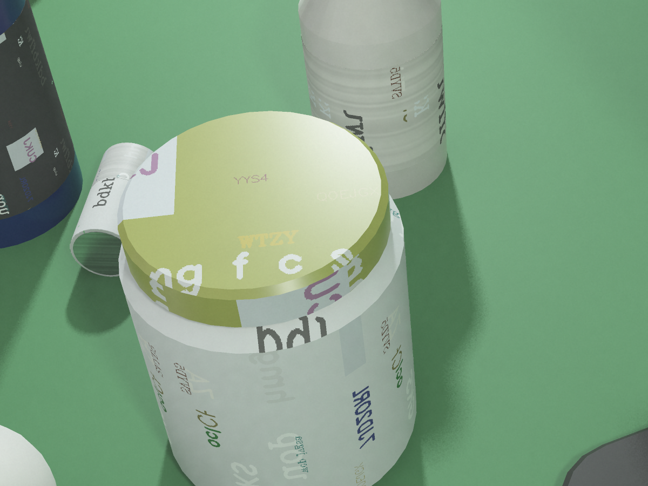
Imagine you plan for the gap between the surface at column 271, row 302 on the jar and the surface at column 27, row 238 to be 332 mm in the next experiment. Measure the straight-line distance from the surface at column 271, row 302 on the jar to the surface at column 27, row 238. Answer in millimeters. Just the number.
204
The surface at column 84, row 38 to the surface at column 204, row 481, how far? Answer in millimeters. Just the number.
279
